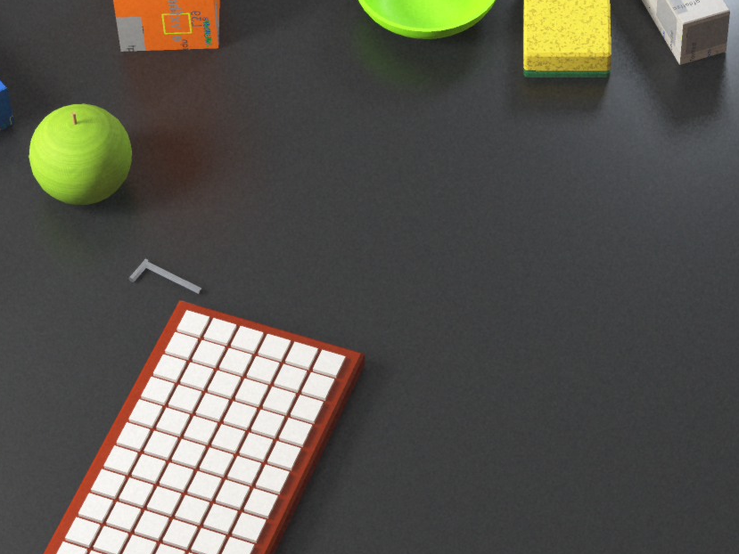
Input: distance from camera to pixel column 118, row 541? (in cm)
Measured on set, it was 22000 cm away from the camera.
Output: Roughly 171 cm. The 22000 cm figure must have the wrong number or unit.
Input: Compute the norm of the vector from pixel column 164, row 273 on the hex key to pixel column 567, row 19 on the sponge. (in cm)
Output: ~34 cm.
